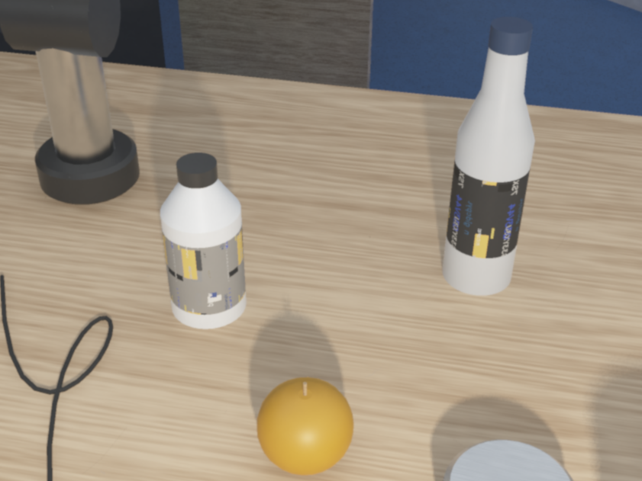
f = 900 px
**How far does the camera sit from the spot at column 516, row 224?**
approx. 73 cm

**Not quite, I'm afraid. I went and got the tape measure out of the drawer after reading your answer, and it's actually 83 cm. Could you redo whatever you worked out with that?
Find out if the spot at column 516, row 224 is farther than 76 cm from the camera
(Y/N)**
Y

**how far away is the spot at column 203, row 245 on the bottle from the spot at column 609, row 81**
approx. 269 cm

